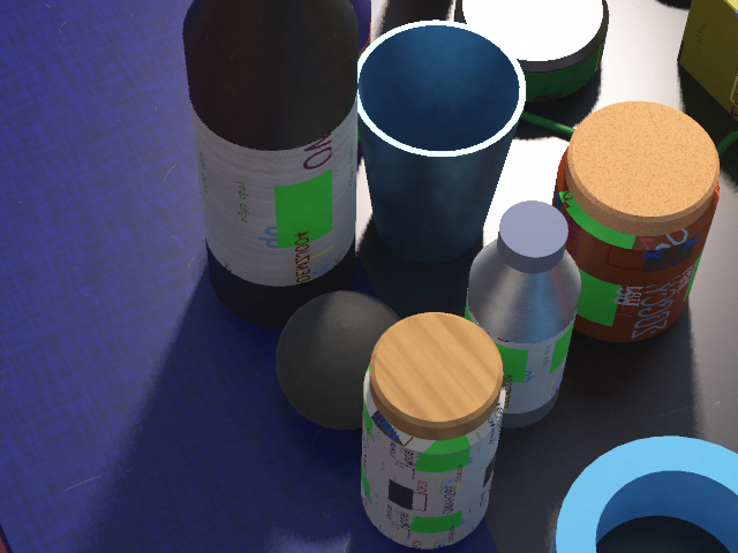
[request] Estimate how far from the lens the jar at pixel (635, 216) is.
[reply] About 81 cm from the camera.
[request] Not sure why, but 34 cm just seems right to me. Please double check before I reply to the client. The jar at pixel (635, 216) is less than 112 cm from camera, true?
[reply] yes
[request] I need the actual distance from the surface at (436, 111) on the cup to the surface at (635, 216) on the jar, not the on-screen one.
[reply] I get 15 cm.
